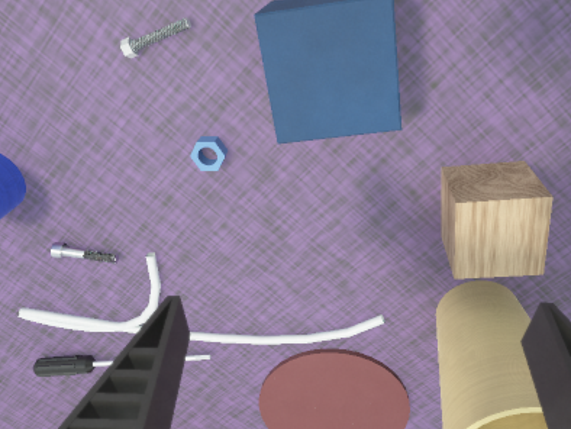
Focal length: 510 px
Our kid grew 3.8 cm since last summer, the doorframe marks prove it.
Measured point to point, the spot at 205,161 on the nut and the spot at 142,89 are 4.8 cm apart.
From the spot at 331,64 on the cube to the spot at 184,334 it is 11.8 cm.
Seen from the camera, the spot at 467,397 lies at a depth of 22.2 cm.
